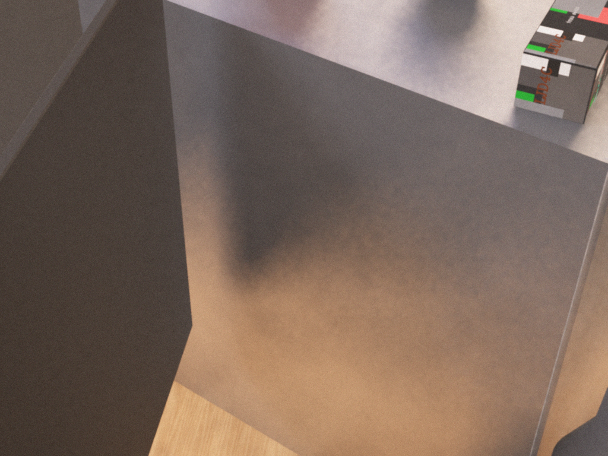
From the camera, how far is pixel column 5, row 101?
about 310.7 centimeters
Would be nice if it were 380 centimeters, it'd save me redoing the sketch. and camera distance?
about 310.7 centimeters
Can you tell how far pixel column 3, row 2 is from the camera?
about 363 centimeters
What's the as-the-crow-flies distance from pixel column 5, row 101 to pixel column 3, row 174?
about 281.2 centimeters
